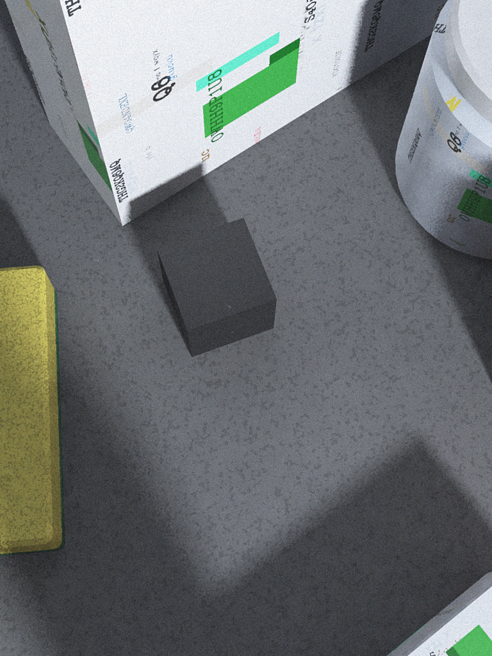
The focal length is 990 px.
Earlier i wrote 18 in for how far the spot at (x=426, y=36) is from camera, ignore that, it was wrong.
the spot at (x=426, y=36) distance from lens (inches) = 17.7
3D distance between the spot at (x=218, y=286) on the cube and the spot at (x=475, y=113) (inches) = 4.5
